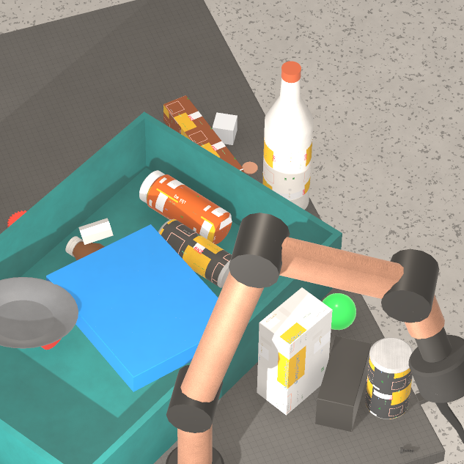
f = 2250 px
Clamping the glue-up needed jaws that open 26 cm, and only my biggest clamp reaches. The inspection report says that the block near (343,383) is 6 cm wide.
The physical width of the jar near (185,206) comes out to 5 cm.
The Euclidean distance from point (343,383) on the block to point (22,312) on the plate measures 49 cm.
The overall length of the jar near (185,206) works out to 16 cm.
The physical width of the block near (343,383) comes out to 6 cm.
